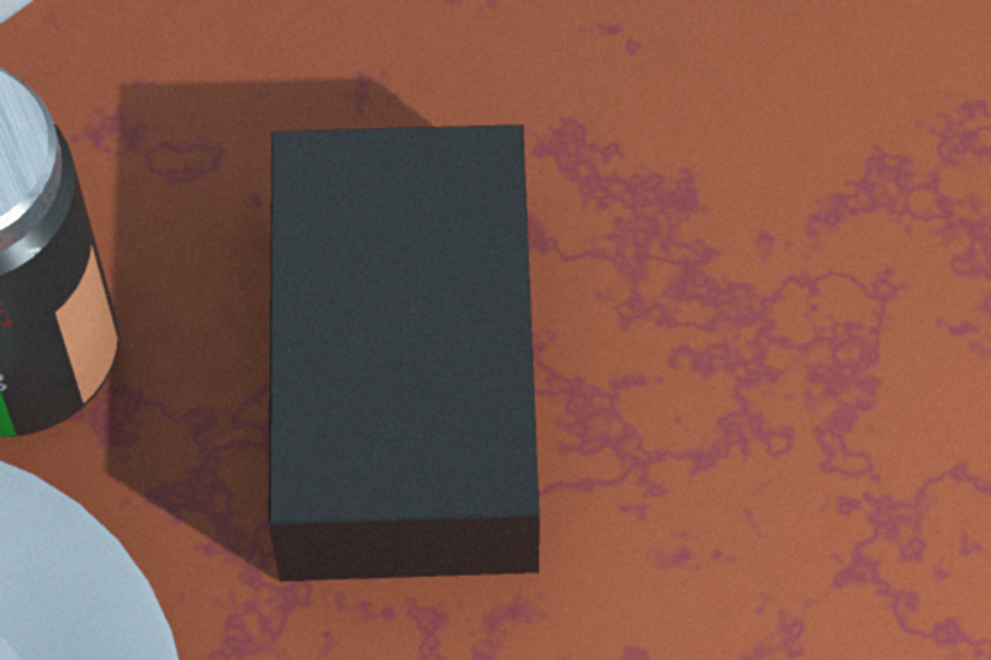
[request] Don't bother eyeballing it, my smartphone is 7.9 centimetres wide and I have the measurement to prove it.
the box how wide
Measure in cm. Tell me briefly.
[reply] 8.2 centimetres wide.
